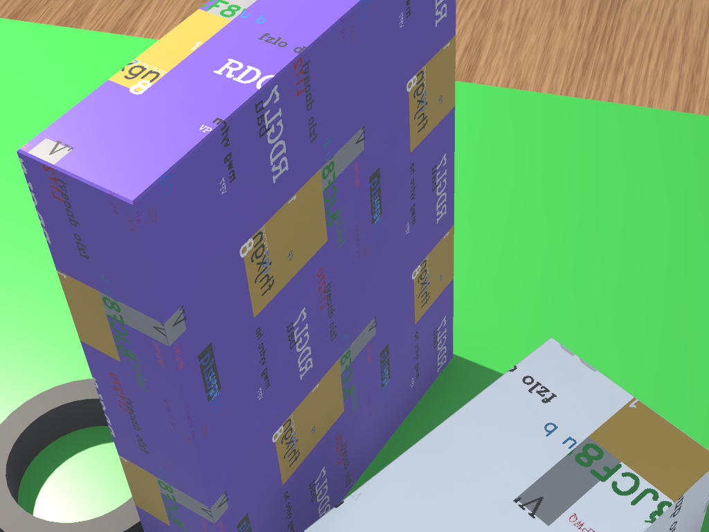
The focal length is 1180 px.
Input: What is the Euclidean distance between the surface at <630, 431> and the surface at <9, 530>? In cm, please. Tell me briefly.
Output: Measured point to point, the surface at <630, 431> and the surface at <9, 530> are 30 centimetres apart.
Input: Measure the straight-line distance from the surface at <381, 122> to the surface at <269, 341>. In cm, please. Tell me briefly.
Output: Straight-line distance, the surface at <381, 122> to the surface at <269, 341>: 10 centimetres.
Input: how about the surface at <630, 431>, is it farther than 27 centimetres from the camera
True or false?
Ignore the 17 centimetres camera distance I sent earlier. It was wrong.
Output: true
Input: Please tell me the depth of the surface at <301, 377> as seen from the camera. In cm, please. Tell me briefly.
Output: The surface at <301, 377> sits 51 centimetres from the camera.
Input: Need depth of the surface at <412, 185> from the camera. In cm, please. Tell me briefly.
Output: Relative to the camera, the surface at <412, 185> sits at a depth of 53 centimetres.
